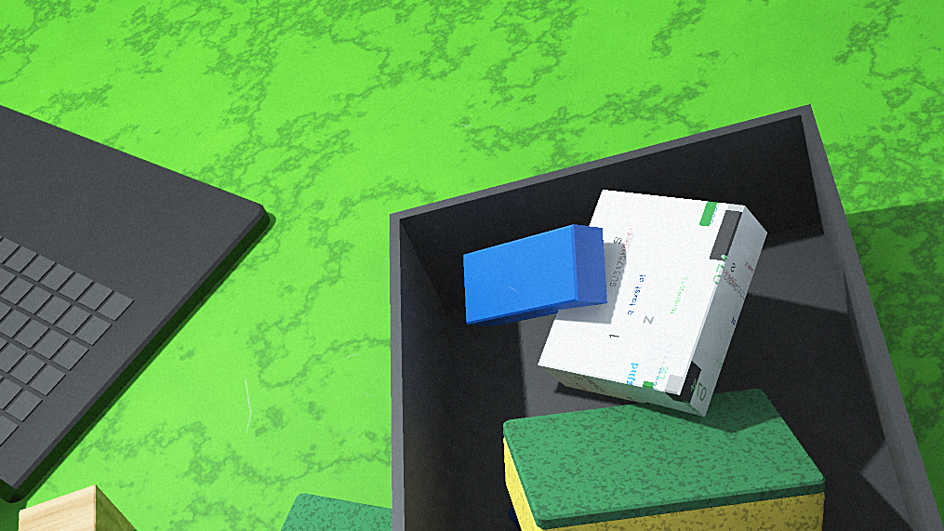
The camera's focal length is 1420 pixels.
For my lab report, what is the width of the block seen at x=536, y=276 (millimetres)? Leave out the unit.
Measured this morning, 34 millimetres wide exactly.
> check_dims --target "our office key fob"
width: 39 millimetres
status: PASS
34
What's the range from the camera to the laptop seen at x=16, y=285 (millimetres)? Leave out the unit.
827
